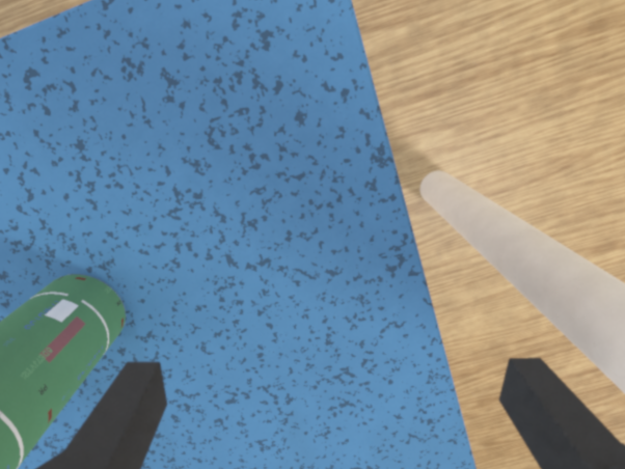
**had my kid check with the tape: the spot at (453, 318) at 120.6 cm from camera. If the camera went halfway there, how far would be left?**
60.3 cm.

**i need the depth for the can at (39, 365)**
18.3 cm.

